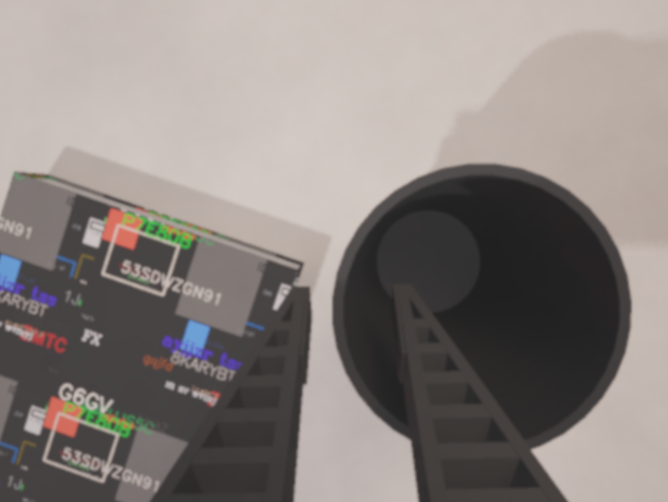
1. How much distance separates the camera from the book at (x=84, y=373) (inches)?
~8 inches
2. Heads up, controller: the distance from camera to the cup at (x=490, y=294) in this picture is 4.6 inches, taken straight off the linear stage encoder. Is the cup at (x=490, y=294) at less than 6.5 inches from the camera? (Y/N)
Y
